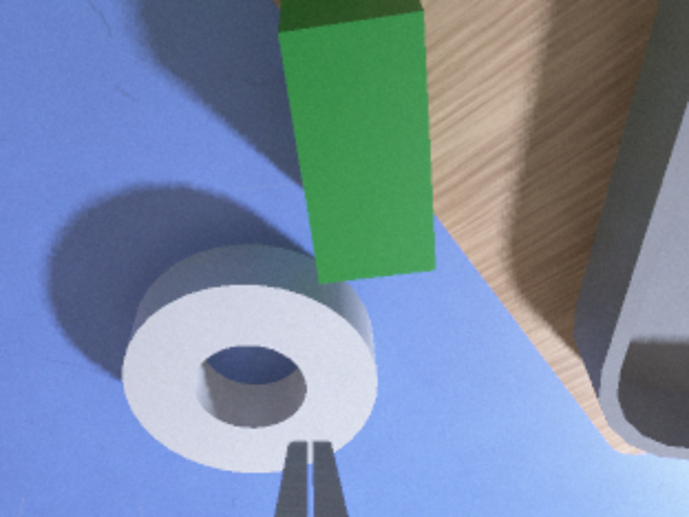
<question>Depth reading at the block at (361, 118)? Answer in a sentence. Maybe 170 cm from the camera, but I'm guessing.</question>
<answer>It's roughly 16 cm from the lens.</answer>
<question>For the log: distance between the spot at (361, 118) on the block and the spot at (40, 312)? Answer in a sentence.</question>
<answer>That's roughly 12.2 cm.</answer>
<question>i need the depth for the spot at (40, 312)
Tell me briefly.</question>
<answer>Depth: 22.9 cm.</answer>
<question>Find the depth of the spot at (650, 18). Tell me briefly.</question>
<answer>Roughly 18.7 cm.</answer>
